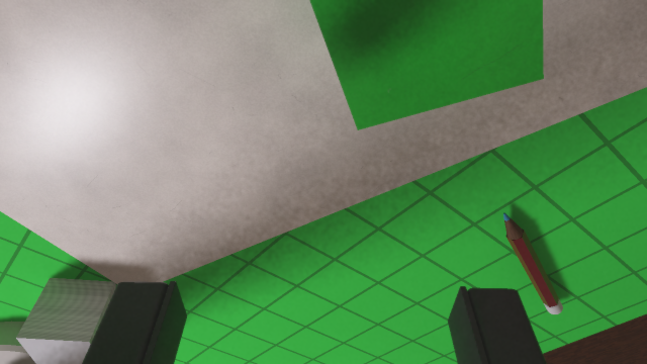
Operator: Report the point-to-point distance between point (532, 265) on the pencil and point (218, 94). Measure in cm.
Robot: 19.7
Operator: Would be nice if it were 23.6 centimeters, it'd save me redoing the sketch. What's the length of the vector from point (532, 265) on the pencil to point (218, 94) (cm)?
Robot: 19.7
